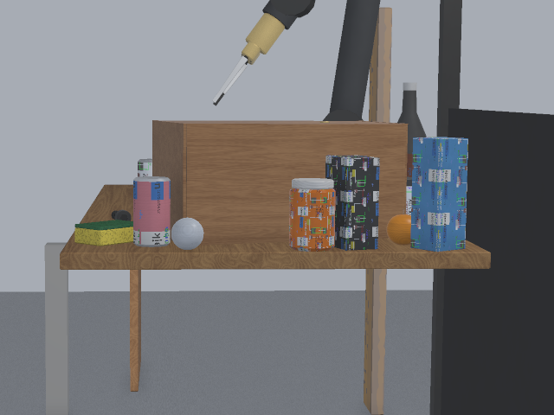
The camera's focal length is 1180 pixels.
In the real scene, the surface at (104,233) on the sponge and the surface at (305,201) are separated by 0.37 m, point to point.
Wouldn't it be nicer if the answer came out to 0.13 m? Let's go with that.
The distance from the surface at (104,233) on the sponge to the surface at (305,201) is 0.37 m.
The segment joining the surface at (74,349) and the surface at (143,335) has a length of 0.41 m.
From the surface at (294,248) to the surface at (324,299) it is 4.55 m.
